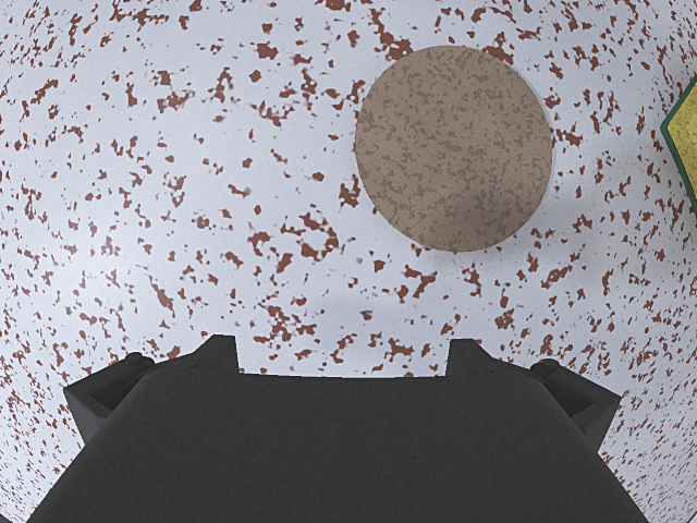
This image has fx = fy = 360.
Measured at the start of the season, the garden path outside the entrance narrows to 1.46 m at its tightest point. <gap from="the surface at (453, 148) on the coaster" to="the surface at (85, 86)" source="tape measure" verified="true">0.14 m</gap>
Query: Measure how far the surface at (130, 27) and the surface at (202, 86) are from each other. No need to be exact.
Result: 0.04 m.
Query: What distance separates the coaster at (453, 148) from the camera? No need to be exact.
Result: 0.11 m.
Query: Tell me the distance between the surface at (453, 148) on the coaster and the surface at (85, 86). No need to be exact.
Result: 0.14 m.
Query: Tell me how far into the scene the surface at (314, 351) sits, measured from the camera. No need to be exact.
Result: 0.13 m.
